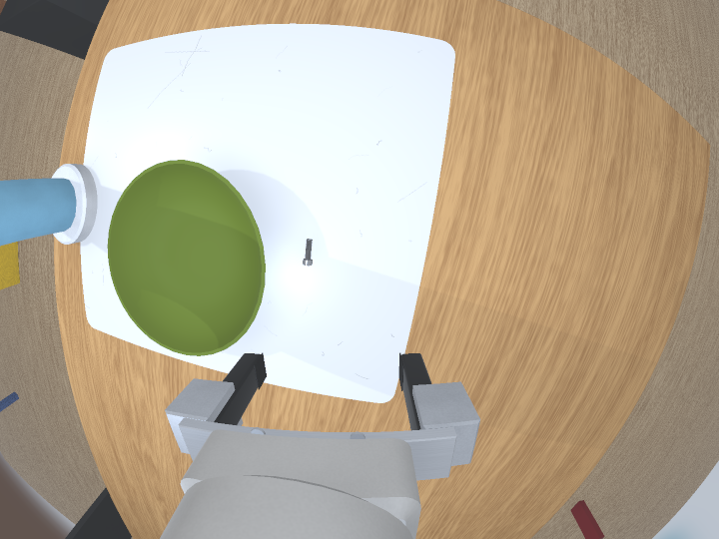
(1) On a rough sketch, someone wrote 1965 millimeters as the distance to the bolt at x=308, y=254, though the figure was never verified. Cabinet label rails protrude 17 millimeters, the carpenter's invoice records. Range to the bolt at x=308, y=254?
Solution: 242 millimeters
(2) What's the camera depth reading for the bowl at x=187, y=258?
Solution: 250 millimeters
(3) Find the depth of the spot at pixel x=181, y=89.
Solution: 220 millimeters
